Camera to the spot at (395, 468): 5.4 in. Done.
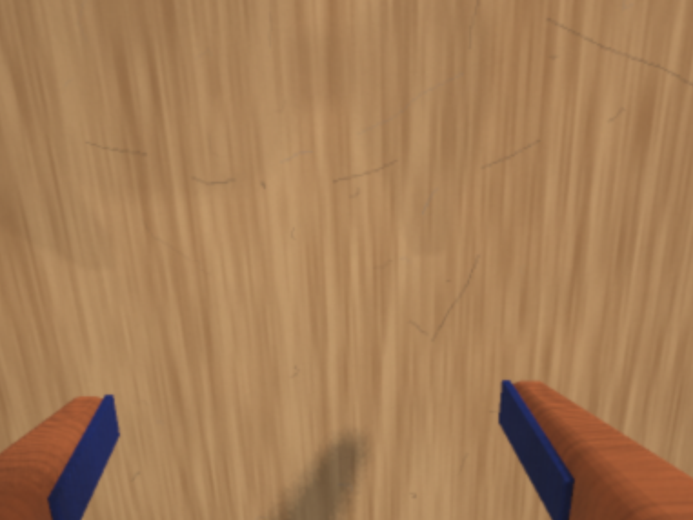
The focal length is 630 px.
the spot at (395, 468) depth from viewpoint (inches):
5.4
